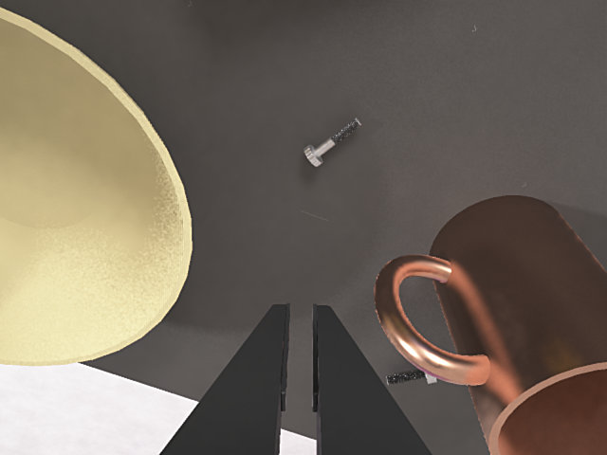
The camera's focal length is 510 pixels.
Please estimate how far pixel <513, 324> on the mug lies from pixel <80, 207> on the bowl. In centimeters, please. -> Around 18.9cm, point to point.
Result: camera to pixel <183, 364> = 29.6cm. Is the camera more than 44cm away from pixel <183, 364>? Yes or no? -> No
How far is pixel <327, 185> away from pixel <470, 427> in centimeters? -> Straight line: 20.2cm.
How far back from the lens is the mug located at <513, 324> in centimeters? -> 17.7cm from the camera.
